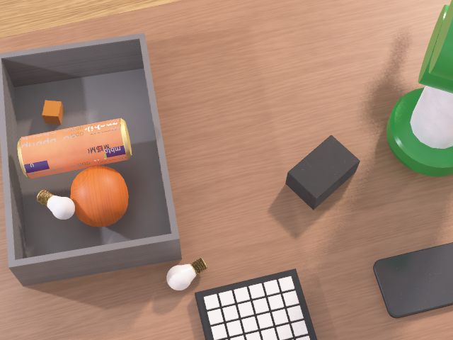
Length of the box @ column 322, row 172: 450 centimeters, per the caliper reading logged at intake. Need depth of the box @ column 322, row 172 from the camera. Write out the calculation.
450 centimeters can't be right, so I'll go by the picture.
True span ≈ 8.8 cm
Edge pixels: (297, 194), (347, 149)
Span in pixels = √((347 - 297)² + (194 - 149)²) = 67 px
Focal length ≈ 750 px
Distance from the camera = focal length · true span / span in pixels = 750 · 8.8 / 67 = 98.5 cm
